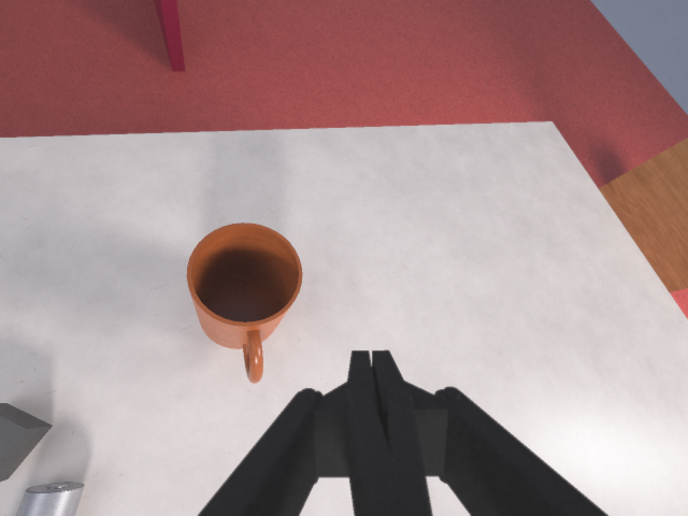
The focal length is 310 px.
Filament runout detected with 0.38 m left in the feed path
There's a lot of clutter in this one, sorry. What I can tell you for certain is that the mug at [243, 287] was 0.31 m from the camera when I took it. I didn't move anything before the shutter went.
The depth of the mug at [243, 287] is 0.31 m.
